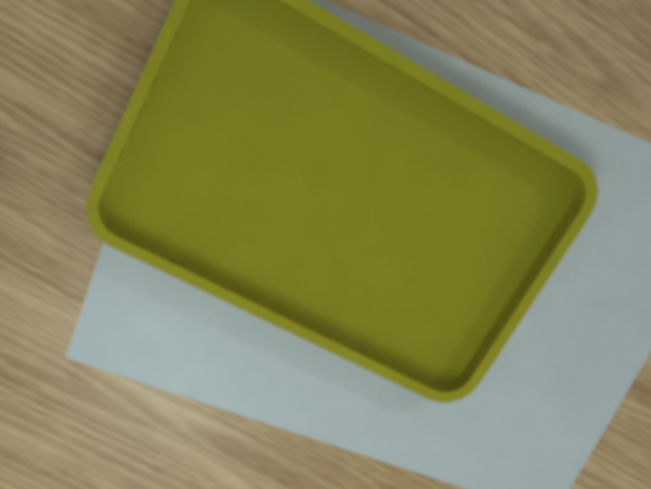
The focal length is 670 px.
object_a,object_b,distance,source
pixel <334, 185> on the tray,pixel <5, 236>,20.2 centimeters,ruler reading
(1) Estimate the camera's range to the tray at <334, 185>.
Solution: 41.3 centimeters
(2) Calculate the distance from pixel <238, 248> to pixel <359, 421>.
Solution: 14.8 centimeters
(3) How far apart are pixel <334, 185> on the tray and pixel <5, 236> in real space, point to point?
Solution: 20.2 centimeters
